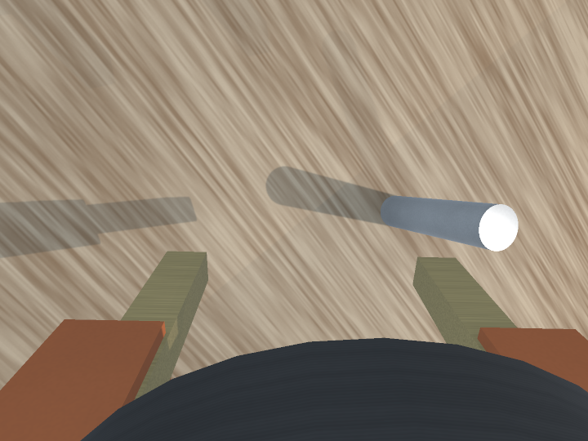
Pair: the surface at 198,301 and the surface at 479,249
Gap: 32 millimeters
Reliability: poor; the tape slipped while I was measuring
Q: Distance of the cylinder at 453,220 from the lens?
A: about 171 millimeters
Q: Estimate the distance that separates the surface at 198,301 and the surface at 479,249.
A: about 211 millimeters
